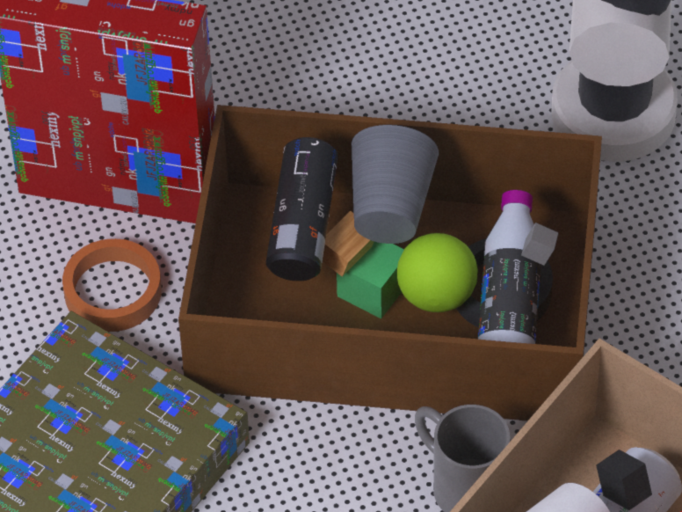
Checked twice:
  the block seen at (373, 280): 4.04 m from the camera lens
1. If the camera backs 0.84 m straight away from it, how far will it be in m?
4.88 m
